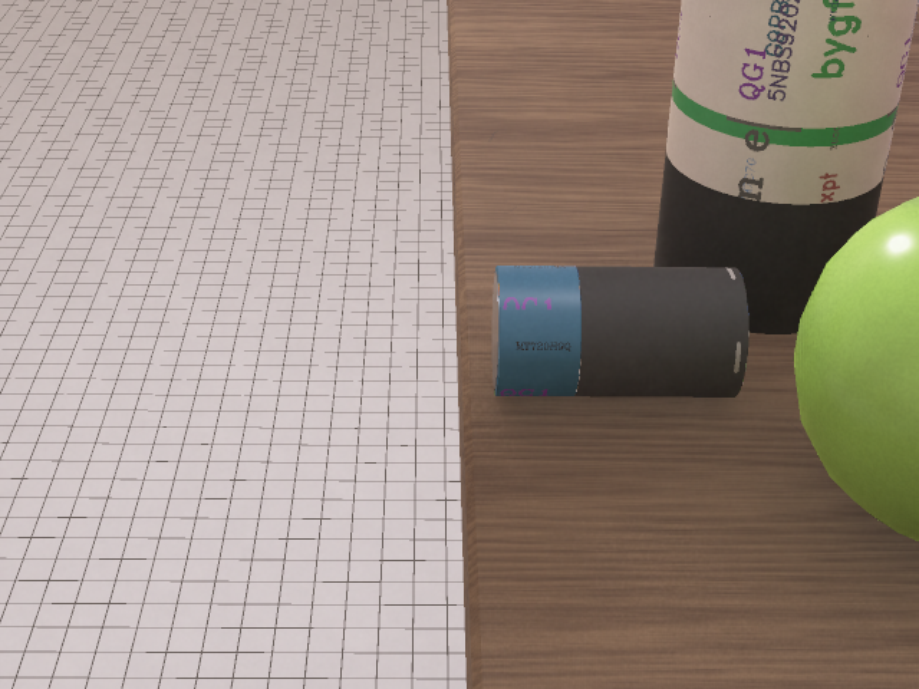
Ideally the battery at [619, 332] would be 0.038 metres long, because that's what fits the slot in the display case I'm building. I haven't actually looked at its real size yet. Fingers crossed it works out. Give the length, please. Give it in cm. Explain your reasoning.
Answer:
Distance from the camera ≈ 34.3 cm
Opposite edges: (492, 330), (748, 332)
Apparent size = √((748 − 492)² + (332 − 330)²) = 256 px
Focal length ≈ 1420 px
Physical size = distance from the camera × apparent size / focal length = 34.3 × 256 / 1420 = 6.2 cm
